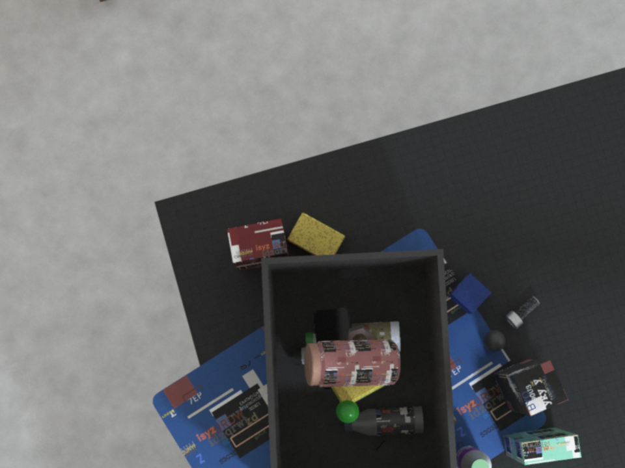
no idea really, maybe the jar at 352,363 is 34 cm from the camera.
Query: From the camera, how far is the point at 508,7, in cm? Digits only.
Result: 296
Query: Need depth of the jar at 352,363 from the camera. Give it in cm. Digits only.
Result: 180
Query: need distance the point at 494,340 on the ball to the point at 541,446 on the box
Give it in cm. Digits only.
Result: 23
